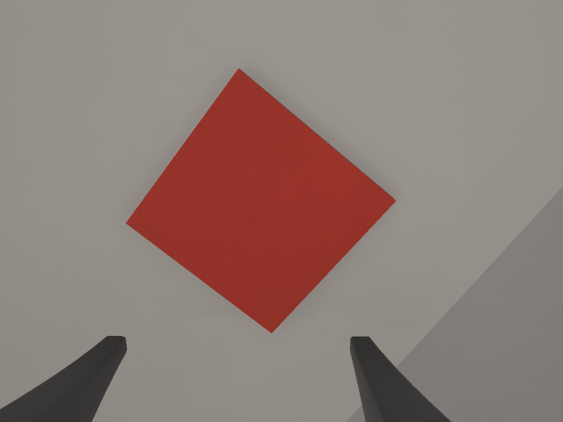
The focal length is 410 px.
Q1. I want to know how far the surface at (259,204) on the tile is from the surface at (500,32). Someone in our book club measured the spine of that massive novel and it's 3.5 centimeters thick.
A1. 7.6 centimeters

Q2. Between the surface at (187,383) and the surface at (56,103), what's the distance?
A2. 9.7 centimeters

